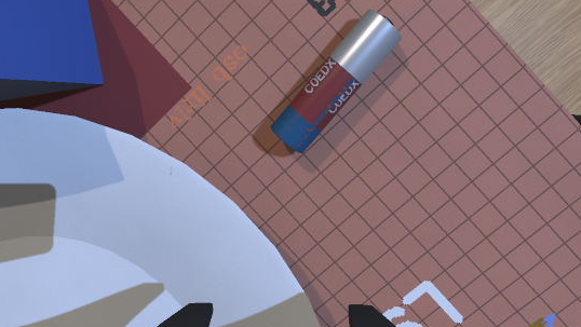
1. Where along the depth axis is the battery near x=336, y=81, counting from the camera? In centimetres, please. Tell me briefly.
Looks like 13.5 centimeters.
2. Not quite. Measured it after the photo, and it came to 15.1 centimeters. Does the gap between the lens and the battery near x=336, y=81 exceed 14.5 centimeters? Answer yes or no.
Yes
